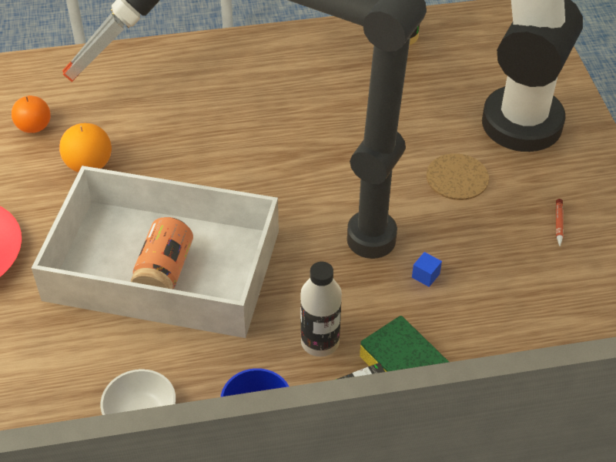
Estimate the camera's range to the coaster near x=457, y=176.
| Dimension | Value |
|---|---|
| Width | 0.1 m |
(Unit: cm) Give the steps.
Actual size ≈ 10.0 cm (from the question)
Edge pixels: (426, 176), (488, 176)
Size in the image = 488 - 426 = 62 px
Focal length ≈ 1060 px
Depth = focal length × actual size / size in the image = 1060 × 10.0 / 62 = 171.0 cm
